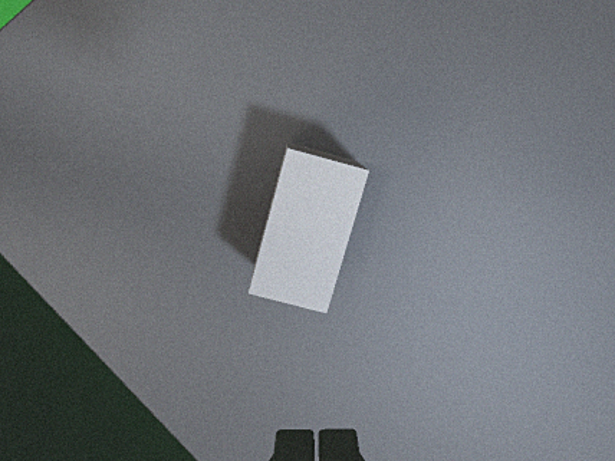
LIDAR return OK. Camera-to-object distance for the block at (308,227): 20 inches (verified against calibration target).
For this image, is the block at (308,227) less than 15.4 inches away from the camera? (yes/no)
No.
